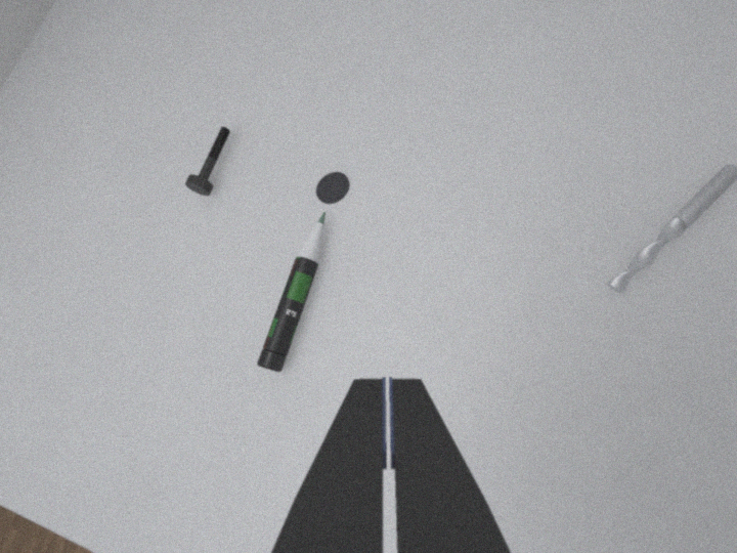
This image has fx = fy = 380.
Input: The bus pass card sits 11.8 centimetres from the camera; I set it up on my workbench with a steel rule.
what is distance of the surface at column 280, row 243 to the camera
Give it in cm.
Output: 26.8
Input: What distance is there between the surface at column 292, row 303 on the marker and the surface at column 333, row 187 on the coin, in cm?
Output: 8.9
